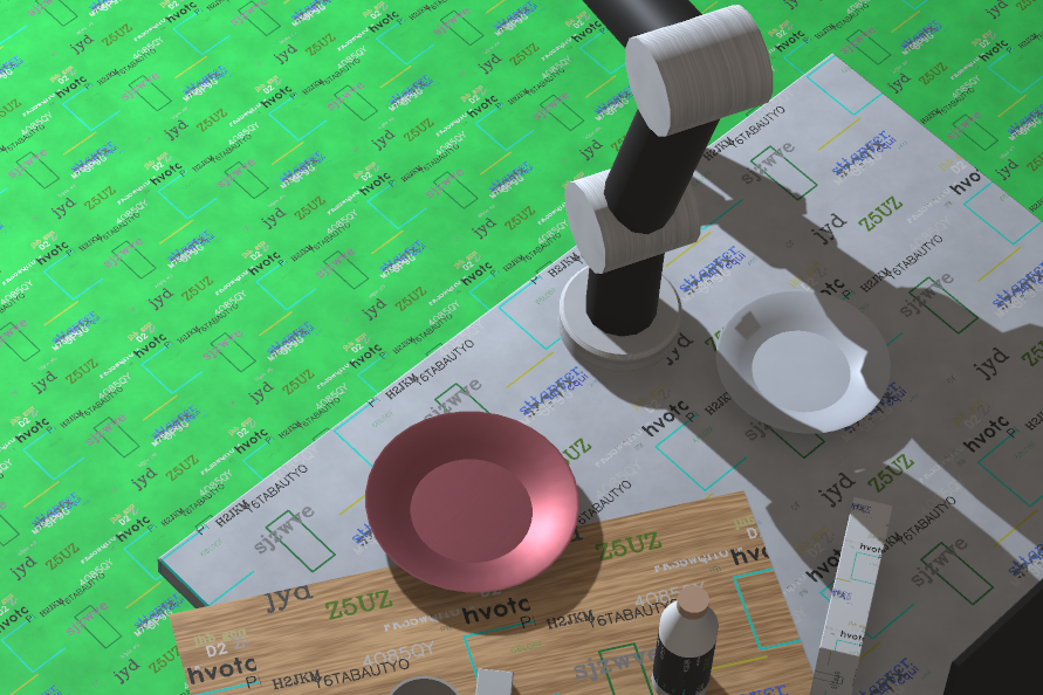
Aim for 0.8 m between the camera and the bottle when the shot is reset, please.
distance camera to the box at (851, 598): 3.9 m
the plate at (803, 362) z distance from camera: 4.2 m
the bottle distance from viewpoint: 3.9 m
